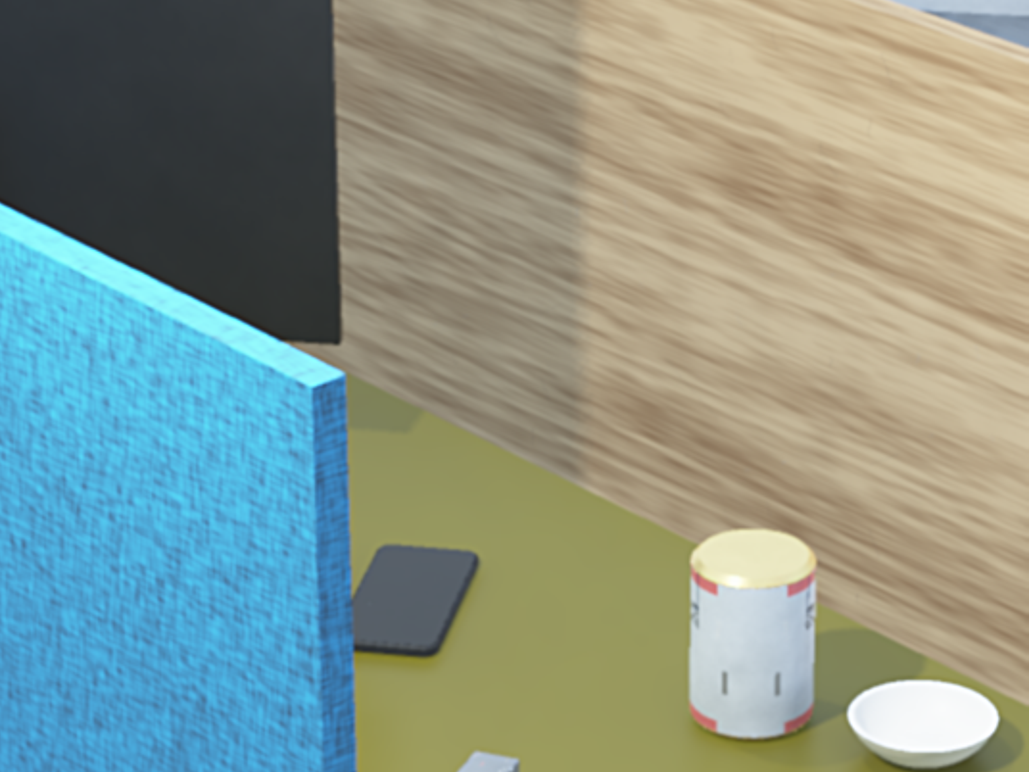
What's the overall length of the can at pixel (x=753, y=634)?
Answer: 0.13 m
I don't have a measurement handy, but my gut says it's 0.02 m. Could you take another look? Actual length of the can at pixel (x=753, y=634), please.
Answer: 0.13 m
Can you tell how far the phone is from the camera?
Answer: 3.01 m
